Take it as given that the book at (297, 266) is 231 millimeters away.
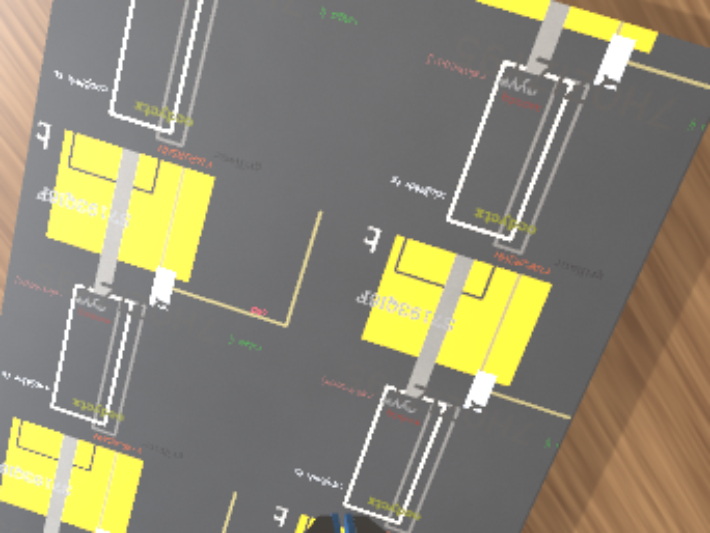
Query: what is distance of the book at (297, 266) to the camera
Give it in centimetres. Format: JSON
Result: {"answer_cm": 23.1}
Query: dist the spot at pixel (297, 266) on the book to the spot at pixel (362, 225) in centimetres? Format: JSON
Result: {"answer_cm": 2.1}
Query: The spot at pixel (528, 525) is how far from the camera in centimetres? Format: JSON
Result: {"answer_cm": 28}
